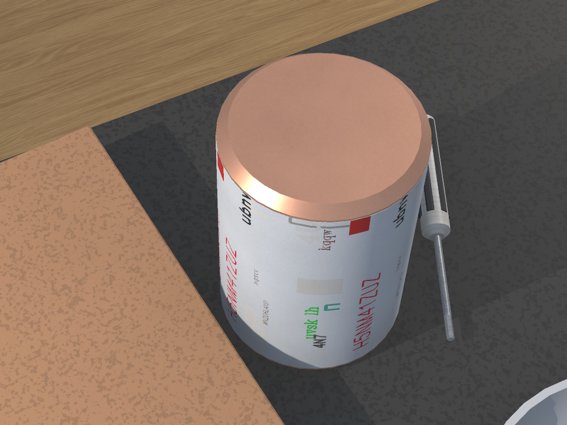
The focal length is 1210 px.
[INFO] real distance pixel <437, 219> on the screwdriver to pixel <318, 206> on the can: 5.1 inches
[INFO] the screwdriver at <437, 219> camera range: 20.1 inches
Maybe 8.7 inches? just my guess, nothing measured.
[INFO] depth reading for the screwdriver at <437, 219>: 20.1 inches
